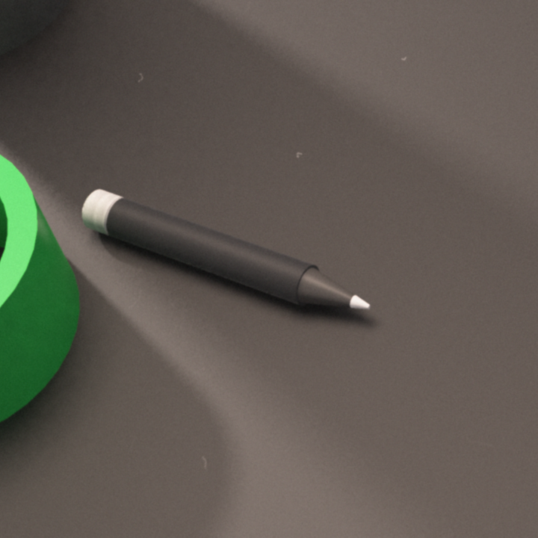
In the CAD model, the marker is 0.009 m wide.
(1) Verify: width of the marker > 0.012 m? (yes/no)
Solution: no
